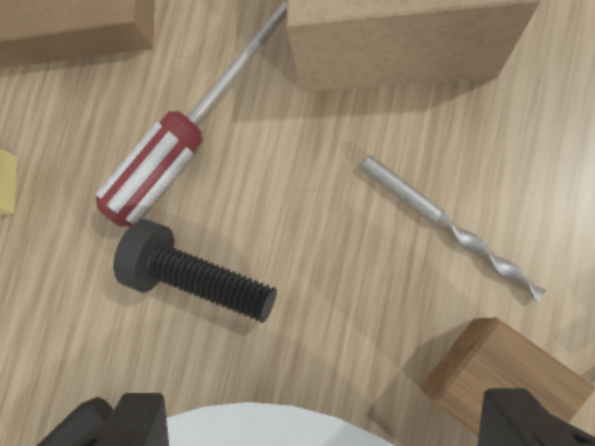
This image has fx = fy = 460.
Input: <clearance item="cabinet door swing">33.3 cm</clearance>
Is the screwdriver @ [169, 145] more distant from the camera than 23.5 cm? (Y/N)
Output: N
